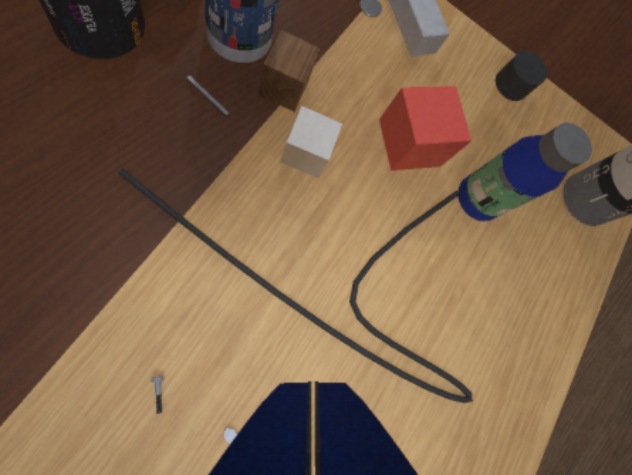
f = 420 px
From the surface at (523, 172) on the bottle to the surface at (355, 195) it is 0.125 m.
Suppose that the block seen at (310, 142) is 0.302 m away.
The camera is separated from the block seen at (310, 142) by 0.302 m.
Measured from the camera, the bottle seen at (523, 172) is 0.288 m away.
